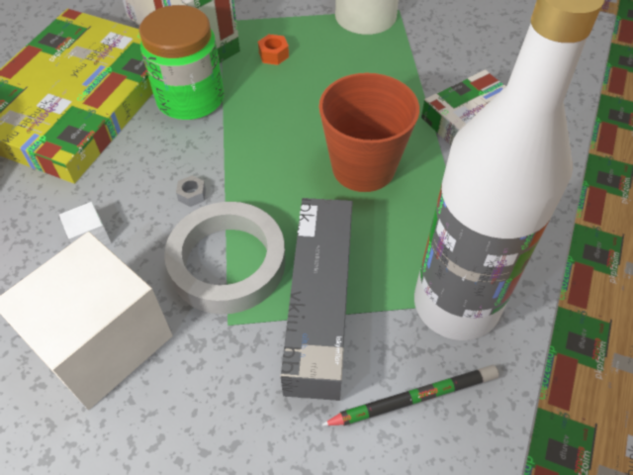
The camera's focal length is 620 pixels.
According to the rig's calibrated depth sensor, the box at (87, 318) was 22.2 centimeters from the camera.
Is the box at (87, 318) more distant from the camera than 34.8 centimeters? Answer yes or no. No
